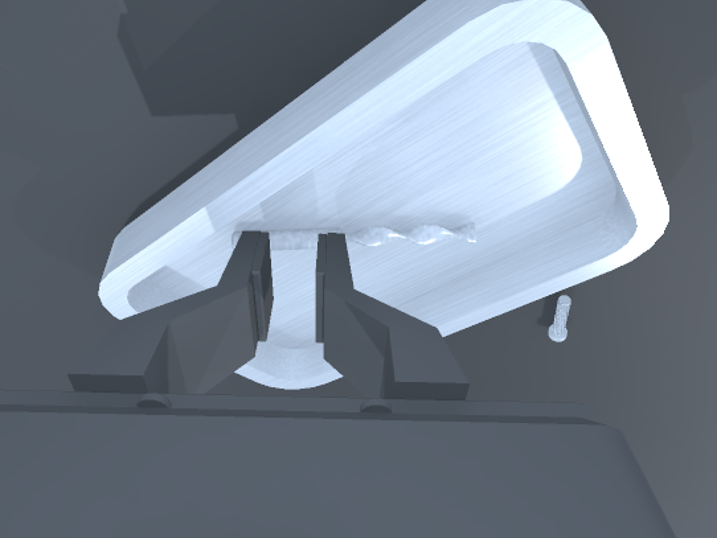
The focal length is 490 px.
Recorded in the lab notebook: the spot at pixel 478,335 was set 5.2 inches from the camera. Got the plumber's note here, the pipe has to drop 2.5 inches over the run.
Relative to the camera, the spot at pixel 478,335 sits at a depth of 5.2 inches.
